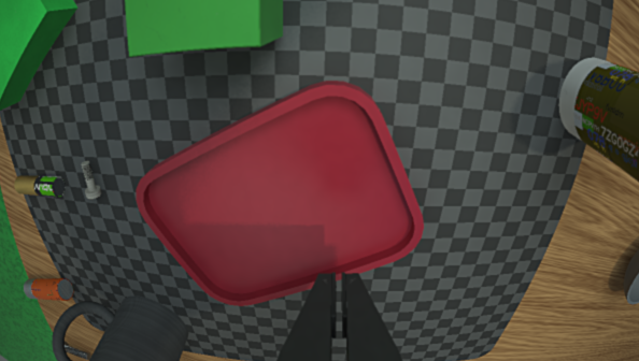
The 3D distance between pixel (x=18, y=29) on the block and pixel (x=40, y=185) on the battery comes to 4.3 inches.
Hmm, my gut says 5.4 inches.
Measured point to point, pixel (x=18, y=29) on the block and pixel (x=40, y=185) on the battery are 4.3 inches apart.
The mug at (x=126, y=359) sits 7.4 inches from the camera.
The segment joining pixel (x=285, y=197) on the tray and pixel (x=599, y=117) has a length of 6.7 inches.
